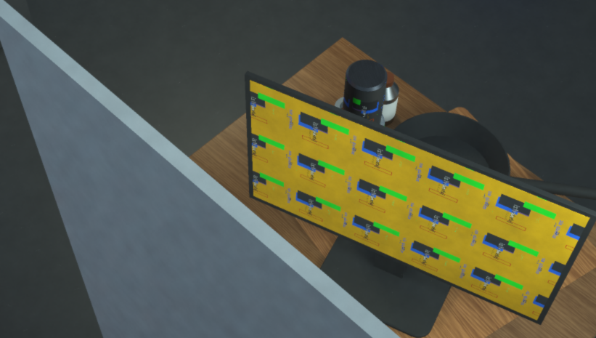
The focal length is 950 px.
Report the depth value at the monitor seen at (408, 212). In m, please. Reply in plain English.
1.48 m, roughly.
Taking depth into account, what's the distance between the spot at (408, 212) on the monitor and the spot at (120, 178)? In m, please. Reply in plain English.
approx 0.47 m
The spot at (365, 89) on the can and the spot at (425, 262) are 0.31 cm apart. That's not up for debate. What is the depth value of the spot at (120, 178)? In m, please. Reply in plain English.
It's about 1.26 m away.
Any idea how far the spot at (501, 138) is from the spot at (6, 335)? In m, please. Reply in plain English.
That's roughly 1.4 m.
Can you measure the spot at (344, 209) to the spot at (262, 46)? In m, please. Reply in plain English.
About 1.33 m.
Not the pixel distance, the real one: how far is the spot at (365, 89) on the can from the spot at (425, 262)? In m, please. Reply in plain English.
0.31 cm can't be right. It looks like about 0.31 m.
